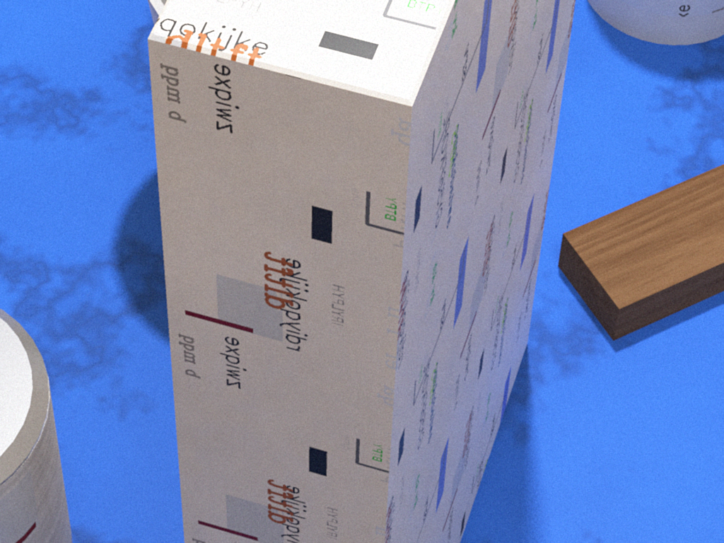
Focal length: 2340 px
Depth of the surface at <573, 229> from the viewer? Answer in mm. 769
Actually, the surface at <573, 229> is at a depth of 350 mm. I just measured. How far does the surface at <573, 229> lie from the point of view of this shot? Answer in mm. 350
